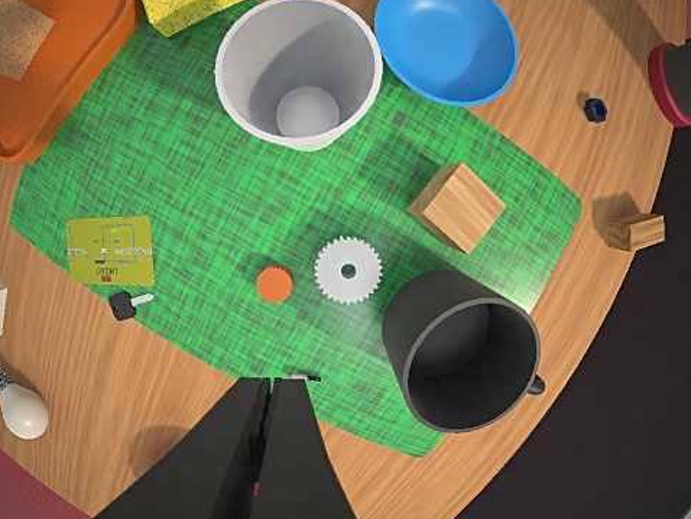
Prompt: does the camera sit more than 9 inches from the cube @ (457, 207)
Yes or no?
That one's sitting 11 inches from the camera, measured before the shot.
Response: Yes.

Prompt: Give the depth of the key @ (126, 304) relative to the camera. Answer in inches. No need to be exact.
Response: Approx. 13 inches.

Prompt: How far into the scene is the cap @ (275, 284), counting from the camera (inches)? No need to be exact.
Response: Approx. 12 inches.

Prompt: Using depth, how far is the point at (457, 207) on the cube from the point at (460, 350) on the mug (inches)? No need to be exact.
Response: Approx. 6 inches.

